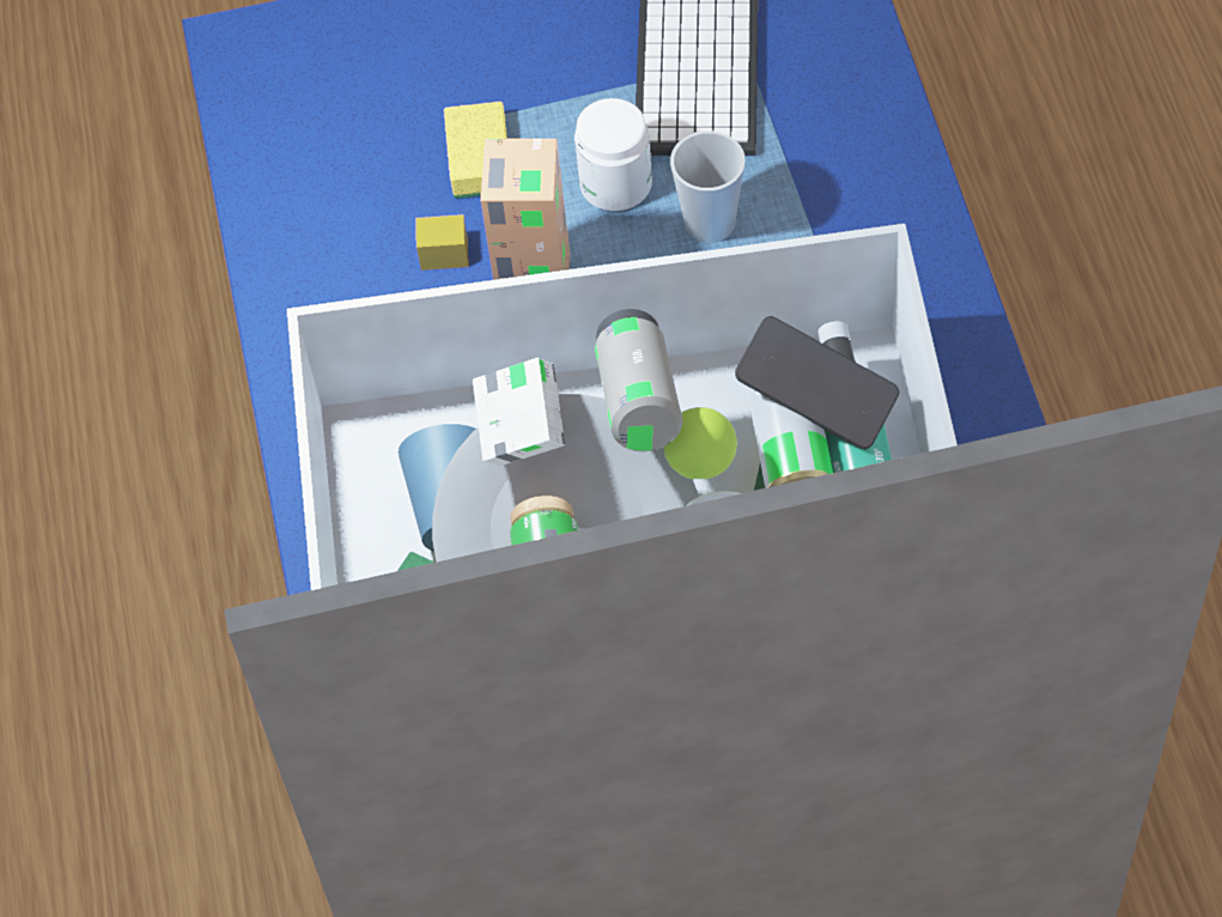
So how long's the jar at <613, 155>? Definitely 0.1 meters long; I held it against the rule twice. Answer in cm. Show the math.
Real size = 10.0 cm (from the question)
Answer: 10.0 cm
